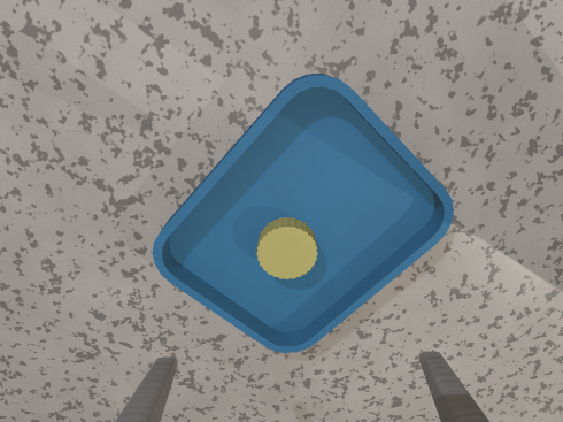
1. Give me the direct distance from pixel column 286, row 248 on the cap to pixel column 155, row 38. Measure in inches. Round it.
5 inches
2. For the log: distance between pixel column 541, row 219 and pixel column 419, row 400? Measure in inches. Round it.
6 inches
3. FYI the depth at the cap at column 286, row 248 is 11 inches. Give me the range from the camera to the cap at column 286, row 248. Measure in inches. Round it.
11 inches
